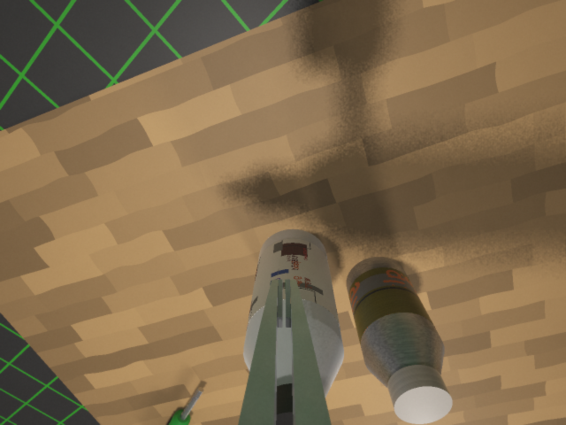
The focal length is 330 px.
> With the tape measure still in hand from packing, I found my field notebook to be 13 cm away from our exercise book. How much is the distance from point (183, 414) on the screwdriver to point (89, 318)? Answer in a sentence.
Between point (183, 414) on the screwdriver and point (89, 318), the distance is 13.4 cm.
